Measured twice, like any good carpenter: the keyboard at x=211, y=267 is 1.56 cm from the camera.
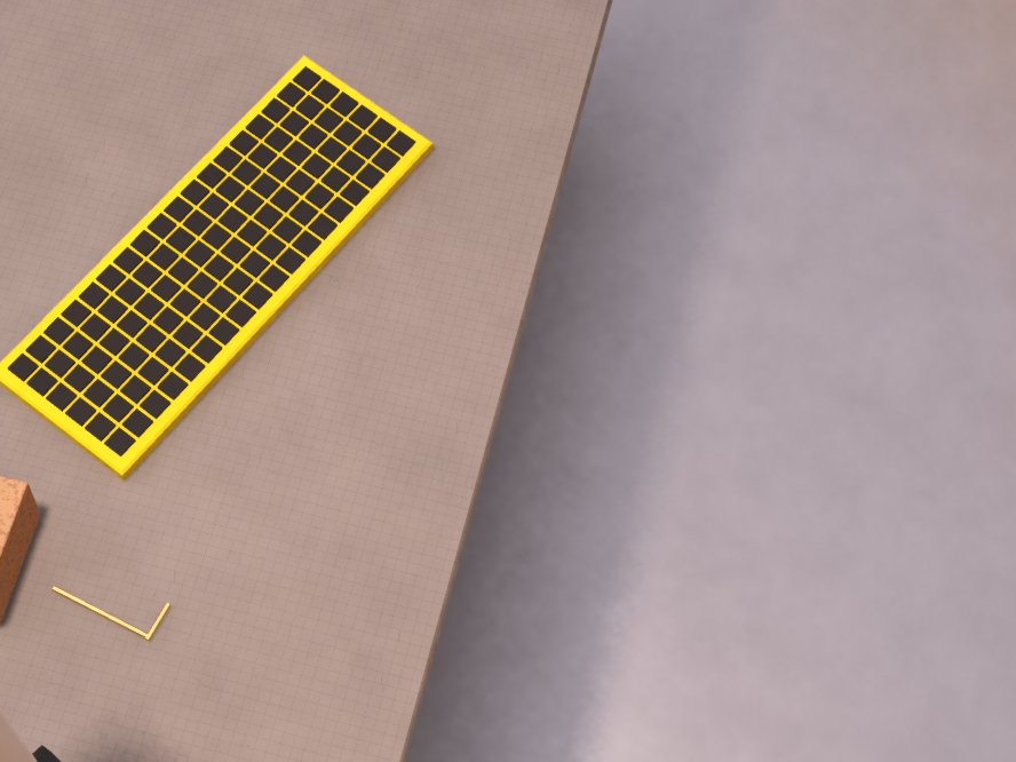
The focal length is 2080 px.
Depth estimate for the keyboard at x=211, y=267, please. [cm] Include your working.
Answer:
1.56 cm can't be right, so I'll go by the picture.
Actual size ≈ 35.7 cm
Opposite edges: (56, 427), (364, 96)
Apparent size = √((364 - 56)² + (427 - 96)²) = 452 px
Depth = focal length · actual size / apparent size = 2080 · 35.7 / 452 = 164.3 cm
